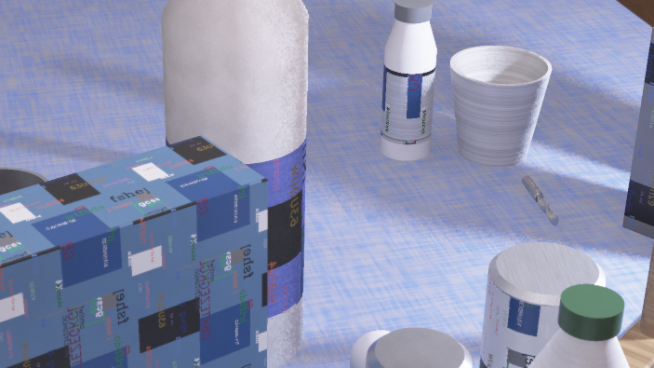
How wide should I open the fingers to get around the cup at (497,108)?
7 cm
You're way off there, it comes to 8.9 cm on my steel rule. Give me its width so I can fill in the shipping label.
8.9 cm
